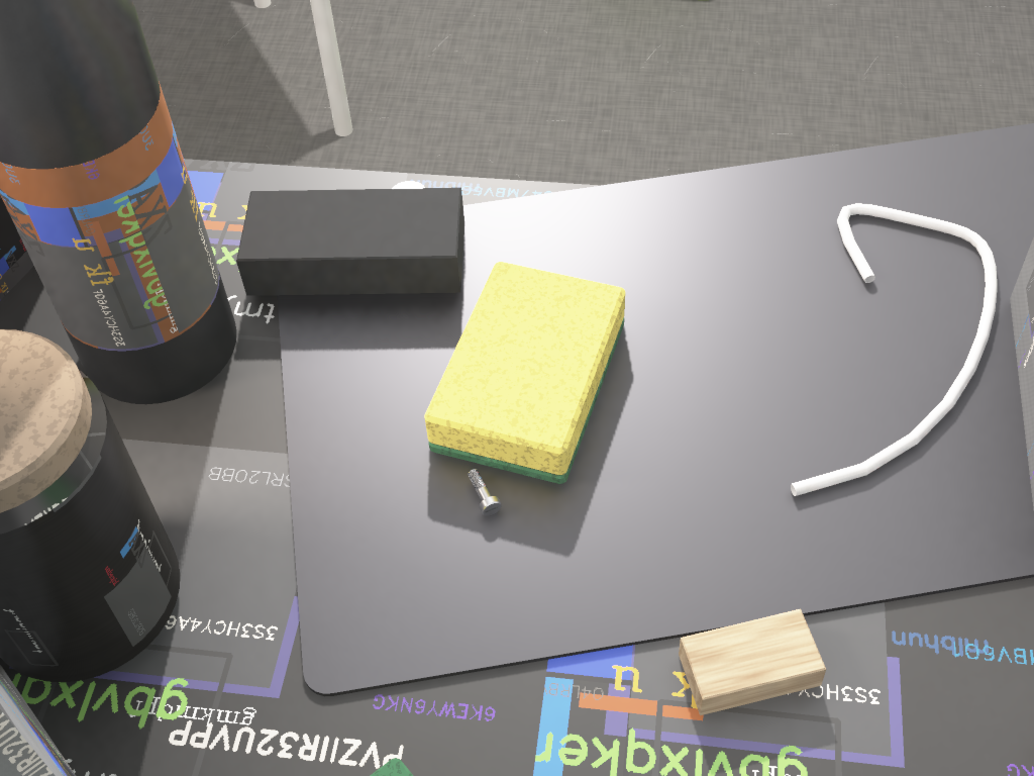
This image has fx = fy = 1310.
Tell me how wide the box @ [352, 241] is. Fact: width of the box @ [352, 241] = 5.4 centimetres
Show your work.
Physical size = 5.4 cm (from the question)
So the width is 5.4 cm.
